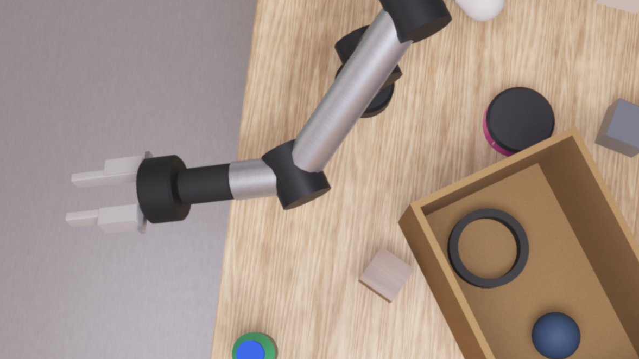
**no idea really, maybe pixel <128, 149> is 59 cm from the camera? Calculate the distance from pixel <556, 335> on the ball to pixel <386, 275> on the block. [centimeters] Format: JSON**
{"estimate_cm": 20.9}

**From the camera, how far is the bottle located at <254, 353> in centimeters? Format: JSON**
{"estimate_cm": 102.1}

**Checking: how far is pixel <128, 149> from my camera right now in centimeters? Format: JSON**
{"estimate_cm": 193.6}

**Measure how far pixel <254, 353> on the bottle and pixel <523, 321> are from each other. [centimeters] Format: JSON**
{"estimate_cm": 34.9}

